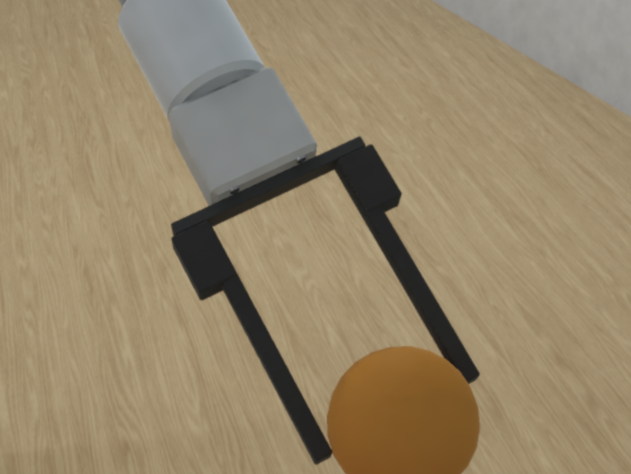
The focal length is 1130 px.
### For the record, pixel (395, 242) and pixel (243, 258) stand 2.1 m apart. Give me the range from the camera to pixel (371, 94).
Pixel (371, 94) sits 3.445 m from the camera.

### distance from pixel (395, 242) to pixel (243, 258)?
In the real scene, pixel (395, 242) and pixel (243, 258) are separated by 2.1 m, point to point.

